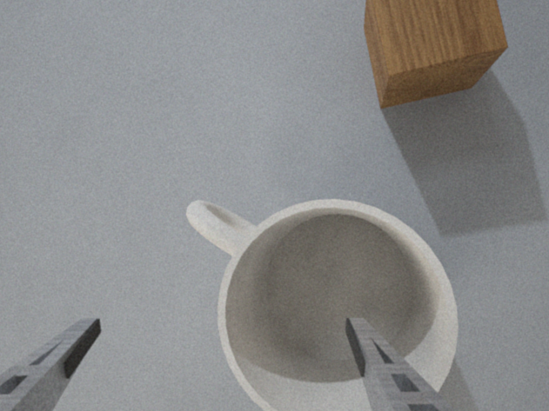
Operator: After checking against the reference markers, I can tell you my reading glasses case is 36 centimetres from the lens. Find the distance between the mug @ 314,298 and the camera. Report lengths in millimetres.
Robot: 206 mm
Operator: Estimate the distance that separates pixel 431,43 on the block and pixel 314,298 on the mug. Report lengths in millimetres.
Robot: 135 mm
